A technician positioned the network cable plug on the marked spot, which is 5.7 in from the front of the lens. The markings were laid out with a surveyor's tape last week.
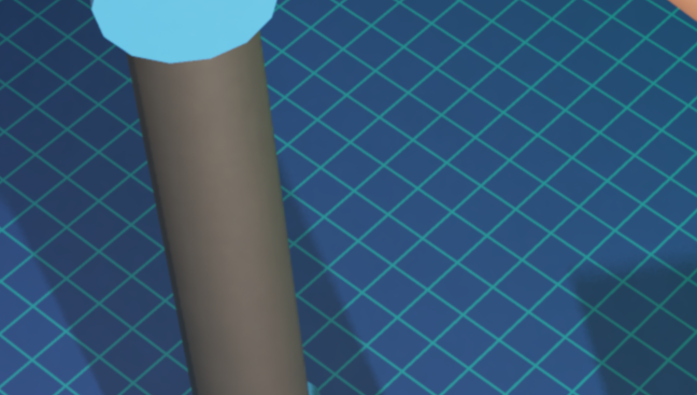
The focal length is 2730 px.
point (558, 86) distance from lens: 55.5 in
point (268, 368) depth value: 40.6 in
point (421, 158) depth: 54.2 in
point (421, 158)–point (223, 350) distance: 14.8 in
